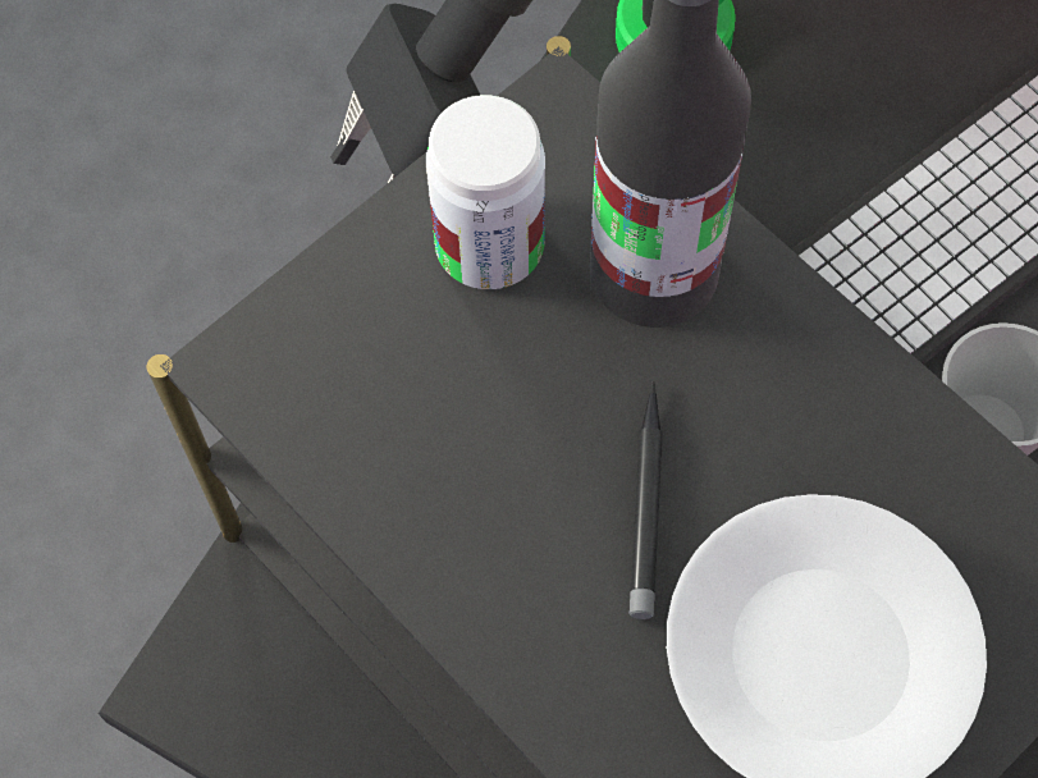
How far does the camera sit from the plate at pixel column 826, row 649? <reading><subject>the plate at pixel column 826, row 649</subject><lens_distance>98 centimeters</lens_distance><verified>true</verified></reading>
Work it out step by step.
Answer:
Depth ≈ 98.0 cm (from the question)
Answer: 98.0 cm
